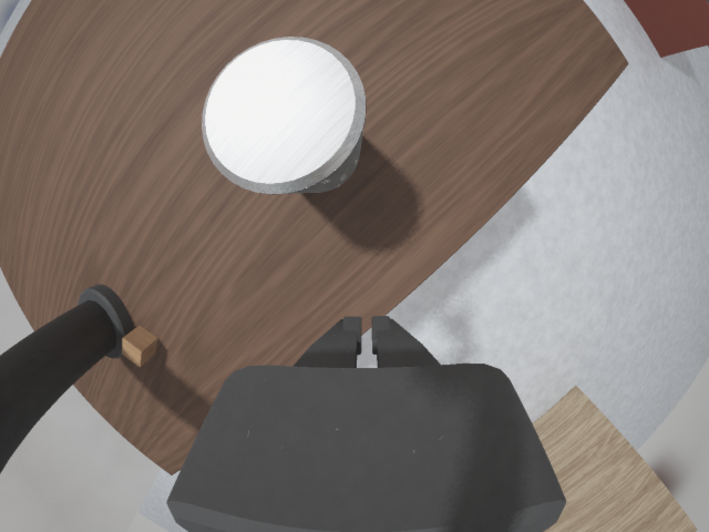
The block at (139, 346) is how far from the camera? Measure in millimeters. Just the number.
223
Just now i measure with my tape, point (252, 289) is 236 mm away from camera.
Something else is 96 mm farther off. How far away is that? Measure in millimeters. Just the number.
332
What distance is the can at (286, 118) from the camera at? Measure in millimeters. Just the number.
90
